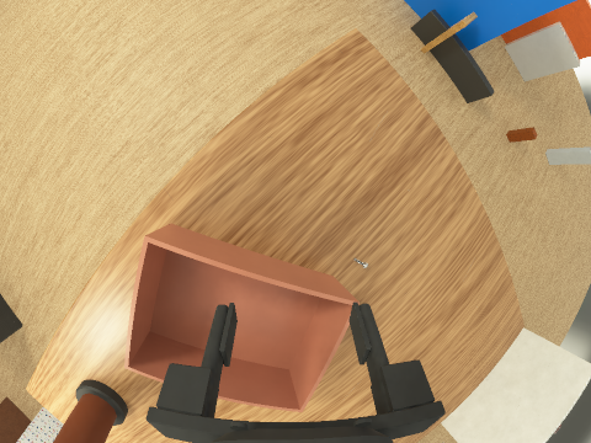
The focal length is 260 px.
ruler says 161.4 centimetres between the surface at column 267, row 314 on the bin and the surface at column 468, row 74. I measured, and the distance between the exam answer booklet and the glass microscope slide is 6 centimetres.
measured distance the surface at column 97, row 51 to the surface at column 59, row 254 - 108.4 centimetres
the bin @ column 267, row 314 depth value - 28.7 centimetres
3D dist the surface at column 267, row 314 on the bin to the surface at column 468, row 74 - 161.4 centimetres
